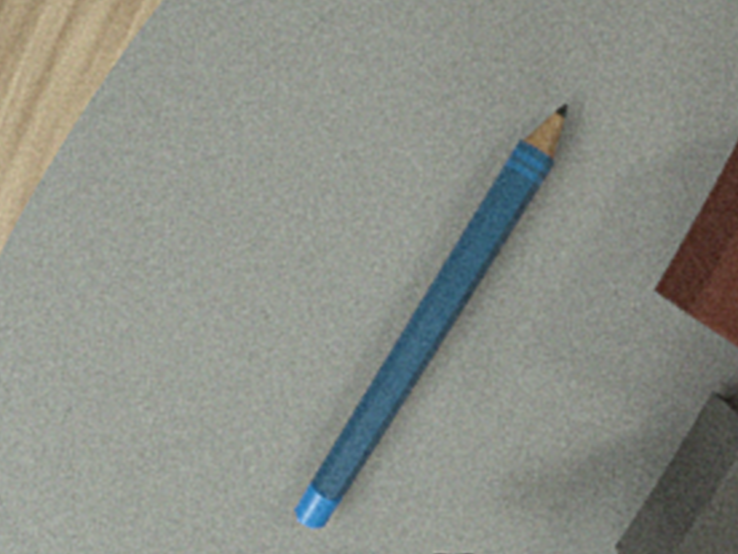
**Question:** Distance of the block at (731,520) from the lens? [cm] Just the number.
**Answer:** 11.6

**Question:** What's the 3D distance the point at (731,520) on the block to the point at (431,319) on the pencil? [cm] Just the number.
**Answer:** 8.2

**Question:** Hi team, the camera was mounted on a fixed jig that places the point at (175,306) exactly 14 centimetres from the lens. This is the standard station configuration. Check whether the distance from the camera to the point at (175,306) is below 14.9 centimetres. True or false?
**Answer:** true

